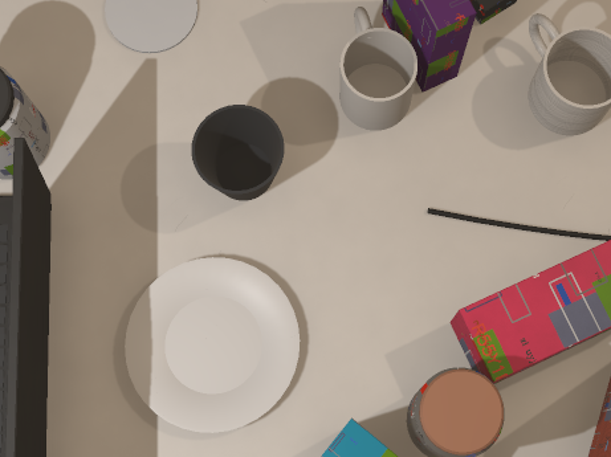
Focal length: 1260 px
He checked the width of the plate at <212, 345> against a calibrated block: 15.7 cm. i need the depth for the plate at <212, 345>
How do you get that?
Real size ≈ 15.7 cm (from the question)
Endpoints: (150, 406), (274, 282)
Apparent size = √((274 - 150)² + (406 - 282)²) = 175 px
Depth = focal length · real size / apparent size = 1260 · 15.7 / 175 = 113.0 cm
